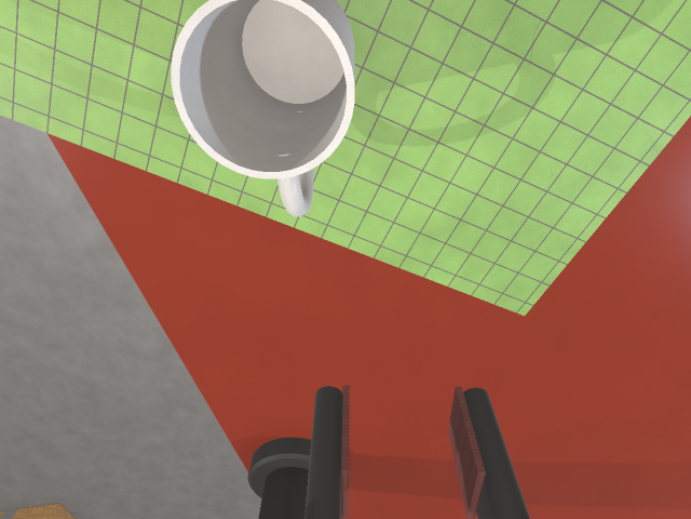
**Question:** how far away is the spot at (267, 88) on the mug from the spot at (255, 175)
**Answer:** Around 11.1 centimeters, point to point.

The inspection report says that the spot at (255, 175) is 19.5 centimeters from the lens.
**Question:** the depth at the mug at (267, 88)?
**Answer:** 28.8 centimeters from the camera.

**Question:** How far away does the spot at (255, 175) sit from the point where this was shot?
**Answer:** 19.5 centimeters, going by the figure you gave.

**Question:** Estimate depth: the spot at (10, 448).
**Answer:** Depth: 169 centimeters.

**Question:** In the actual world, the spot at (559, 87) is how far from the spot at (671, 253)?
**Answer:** Straight line: 16.8 centimeters.

